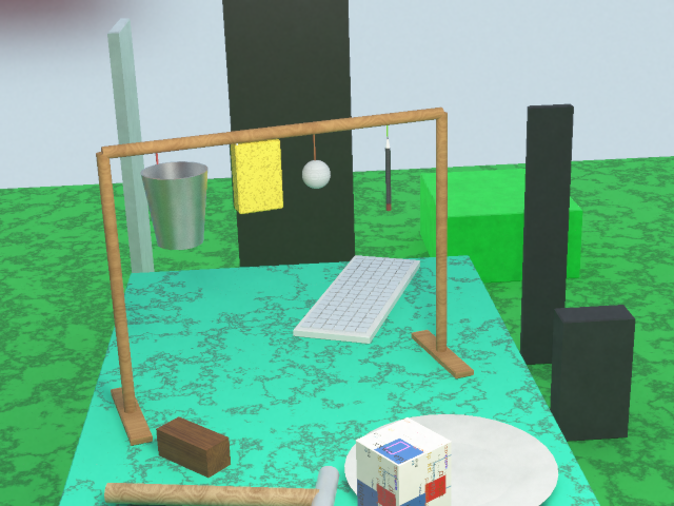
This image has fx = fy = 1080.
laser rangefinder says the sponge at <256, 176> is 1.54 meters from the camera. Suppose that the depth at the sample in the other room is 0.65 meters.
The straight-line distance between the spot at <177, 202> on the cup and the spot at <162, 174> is 0.08 meters.
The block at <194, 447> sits 1.43 meters from the camera.
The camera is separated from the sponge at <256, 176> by 1.54 meters.
